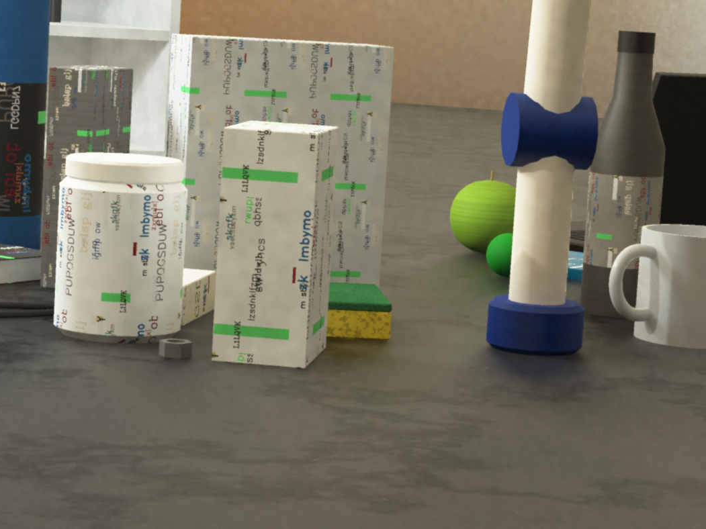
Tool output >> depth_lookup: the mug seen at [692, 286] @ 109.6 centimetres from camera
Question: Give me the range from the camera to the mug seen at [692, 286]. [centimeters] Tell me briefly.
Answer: The camera is 109.6 centimetres from the mug seen at [692, 286].

